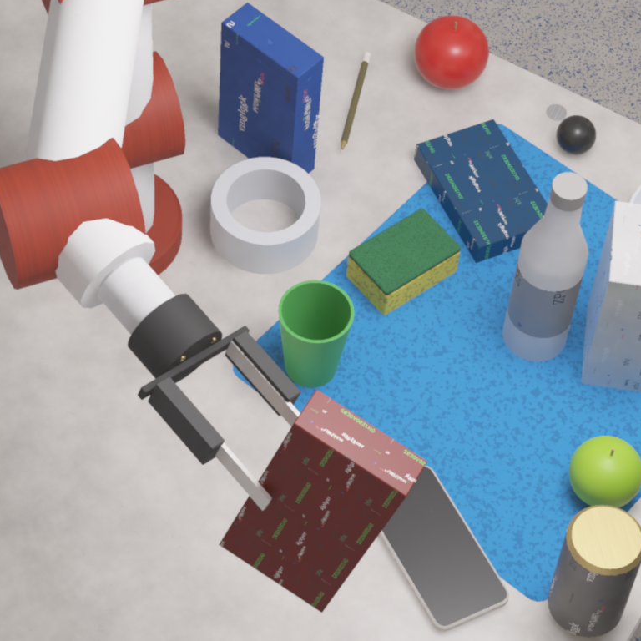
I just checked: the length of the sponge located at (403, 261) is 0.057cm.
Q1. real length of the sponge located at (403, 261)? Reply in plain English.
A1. Roughly 10cm. The 0.057cm figure must have the wrong number or unit.

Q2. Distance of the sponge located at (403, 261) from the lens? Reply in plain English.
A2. 214cm from the camera.

